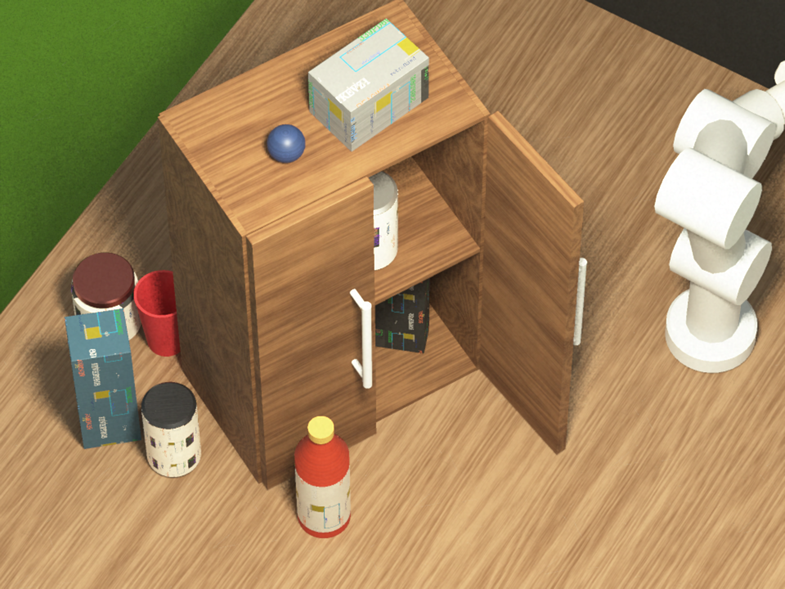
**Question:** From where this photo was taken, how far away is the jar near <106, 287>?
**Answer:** ~438 cm

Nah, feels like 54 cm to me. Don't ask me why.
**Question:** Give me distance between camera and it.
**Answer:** ~438 cm

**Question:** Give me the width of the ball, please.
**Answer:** ~4 cm

